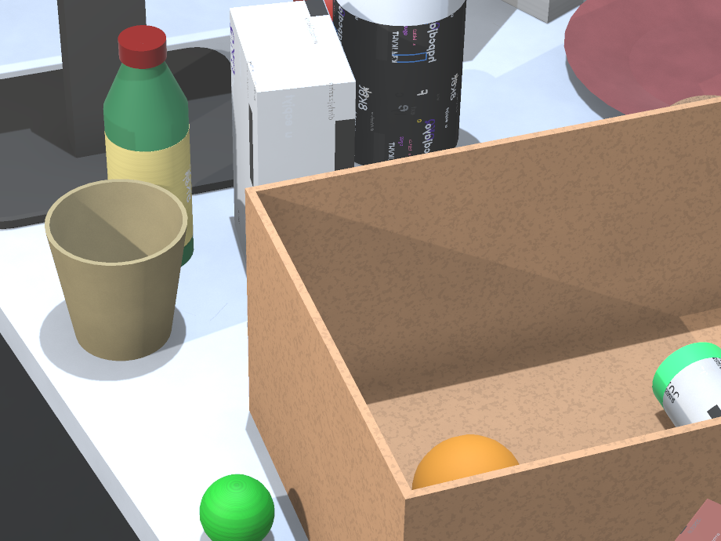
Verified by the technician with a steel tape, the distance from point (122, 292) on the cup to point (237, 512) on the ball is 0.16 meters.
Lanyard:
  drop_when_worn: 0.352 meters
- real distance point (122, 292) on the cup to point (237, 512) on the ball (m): 0.16
